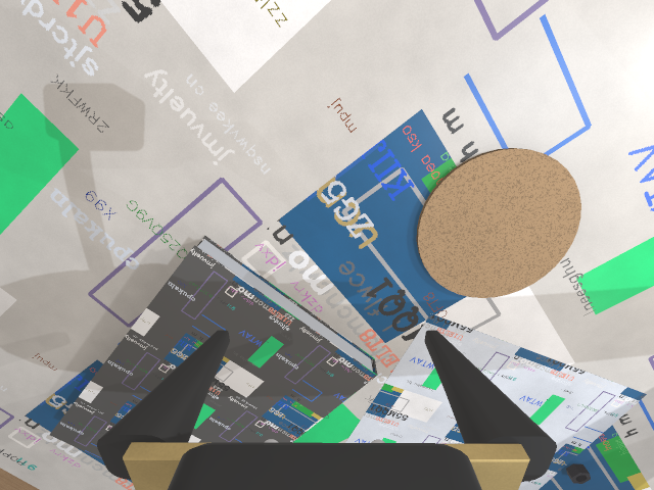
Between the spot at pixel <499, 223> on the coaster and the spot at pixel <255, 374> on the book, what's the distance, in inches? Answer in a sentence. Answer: The vector from the spot at pixel <499, 223> on the coaster to the spot at pixel <255, 374> on the book has a length of 8.1 inches.
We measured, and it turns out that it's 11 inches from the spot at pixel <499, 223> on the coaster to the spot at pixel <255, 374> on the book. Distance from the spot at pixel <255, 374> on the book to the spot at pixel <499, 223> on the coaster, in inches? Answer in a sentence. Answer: The straight-line distance between the spot at pixel <499, 223> on the coaster and the spot at pixel <255, 374> on the book is 11 inches.
